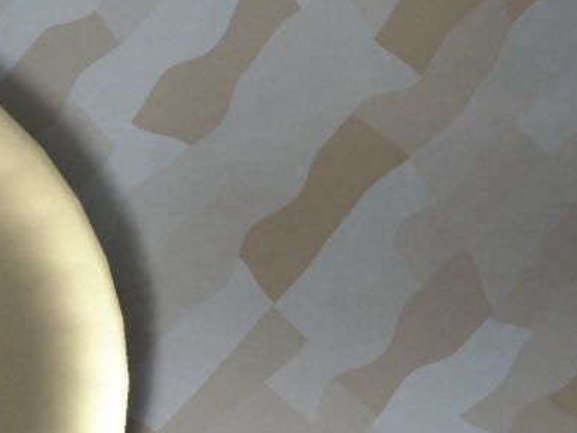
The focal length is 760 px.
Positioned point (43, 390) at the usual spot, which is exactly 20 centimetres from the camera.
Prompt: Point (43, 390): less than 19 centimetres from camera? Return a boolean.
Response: false

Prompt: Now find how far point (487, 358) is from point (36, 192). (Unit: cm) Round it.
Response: 13 centimetres

